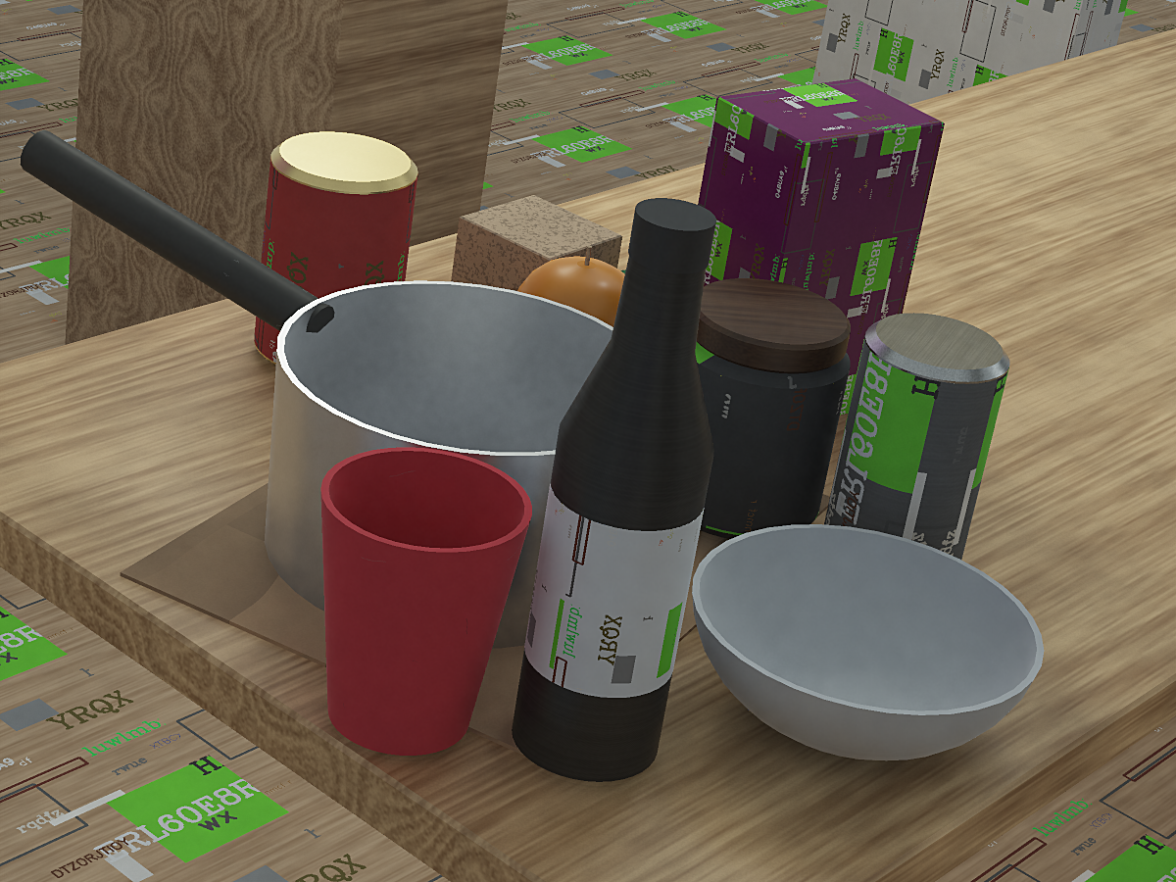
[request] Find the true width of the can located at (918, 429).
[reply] 64mm
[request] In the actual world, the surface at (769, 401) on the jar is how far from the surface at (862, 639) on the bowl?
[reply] 119mm
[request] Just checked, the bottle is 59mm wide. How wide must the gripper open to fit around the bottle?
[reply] 59mm
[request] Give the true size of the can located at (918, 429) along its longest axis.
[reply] 103mm
